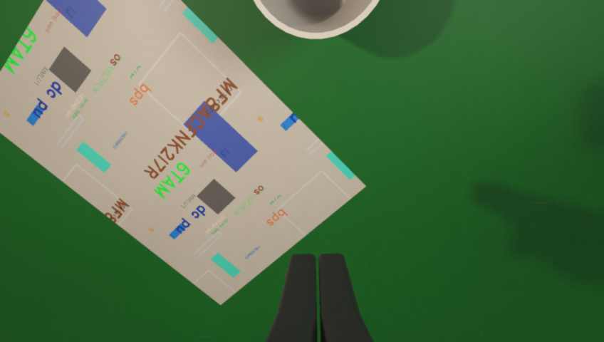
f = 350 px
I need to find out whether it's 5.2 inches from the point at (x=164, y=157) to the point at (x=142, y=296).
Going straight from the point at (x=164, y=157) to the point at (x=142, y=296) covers 6.8 inches.
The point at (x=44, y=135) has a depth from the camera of 12.6 inches.
